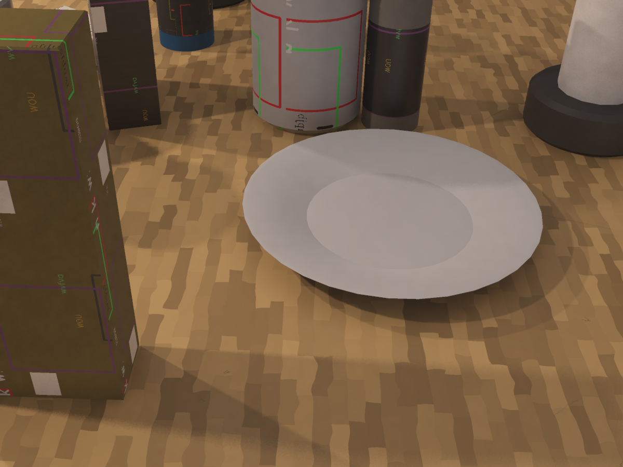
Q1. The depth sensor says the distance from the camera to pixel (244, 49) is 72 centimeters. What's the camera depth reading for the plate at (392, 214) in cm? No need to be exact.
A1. 50 centimeters

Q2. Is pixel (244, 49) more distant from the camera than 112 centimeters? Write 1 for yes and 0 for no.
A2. 0

